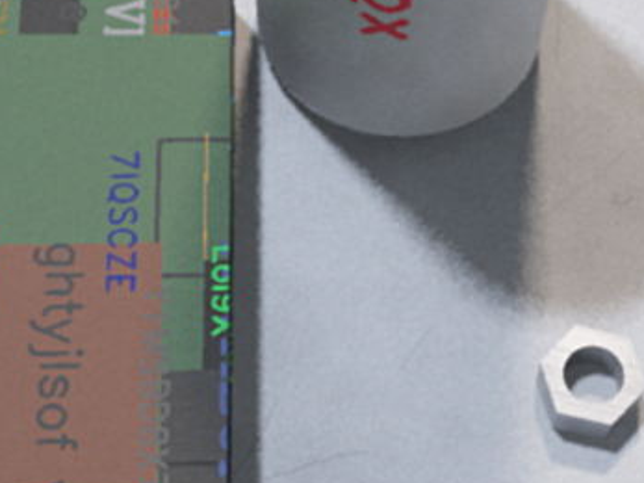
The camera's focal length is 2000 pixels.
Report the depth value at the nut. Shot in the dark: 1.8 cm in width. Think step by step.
Physical span ≈ 1.8 cm
Opposite edges: (539, 371), (642, 395)
Span in the image = √((642 − 539)² + (395 − 371)²) = 106 px
Distance from the camera = focal length × physical span / span in the image = 2000 × 1.8 / 106 = 34.0 cm
